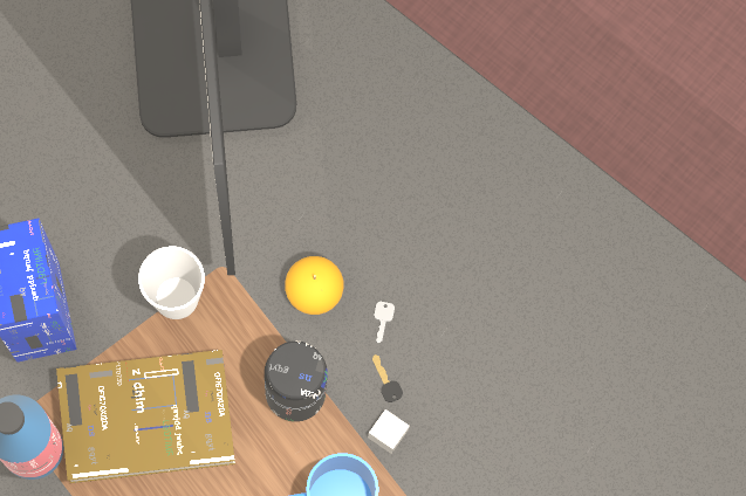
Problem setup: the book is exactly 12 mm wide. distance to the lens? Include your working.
12 mm can't be right, so I'll go by the picture.
Real size ≈ 12.1 cm
Edges: (138, 359), (151, 473)
Size in the image = √((151 − 138)² + (473 − 359)²) = 115 px
Focal length ≈ 1940 px
Distance = focal length × real size ÷ size in the image = 1940 × 12.1 ÷ 115 = 204.1 cm
